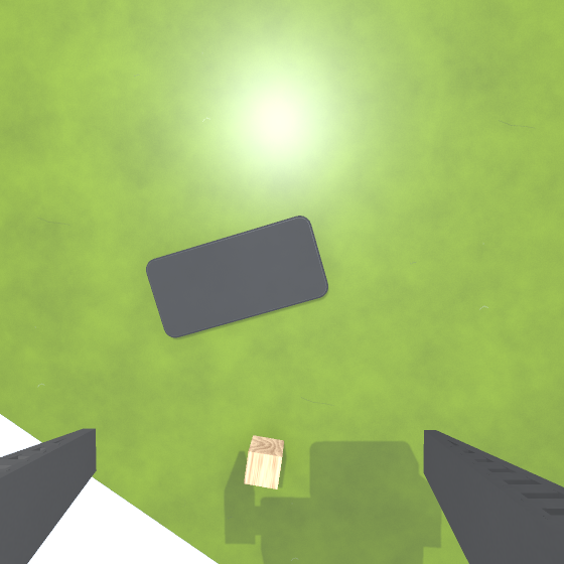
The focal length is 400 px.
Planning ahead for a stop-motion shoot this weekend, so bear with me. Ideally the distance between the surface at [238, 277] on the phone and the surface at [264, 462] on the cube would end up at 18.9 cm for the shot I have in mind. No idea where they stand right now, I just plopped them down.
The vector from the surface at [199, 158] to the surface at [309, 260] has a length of 12.5 cm.
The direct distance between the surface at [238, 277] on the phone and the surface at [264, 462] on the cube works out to 15.2 cm.
